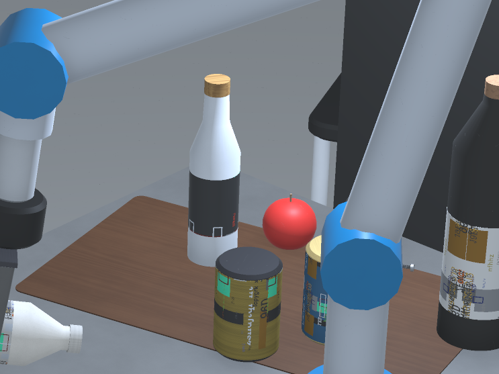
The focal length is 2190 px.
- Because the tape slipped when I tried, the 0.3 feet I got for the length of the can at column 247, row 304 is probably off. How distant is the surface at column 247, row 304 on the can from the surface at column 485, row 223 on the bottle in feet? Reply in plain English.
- ~0.9 feet
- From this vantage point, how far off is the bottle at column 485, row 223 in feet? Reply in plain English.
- 7.8 feet from the camera.
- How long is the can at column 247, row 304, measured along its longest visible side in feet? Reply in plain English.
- 0.4 feet, roughly.
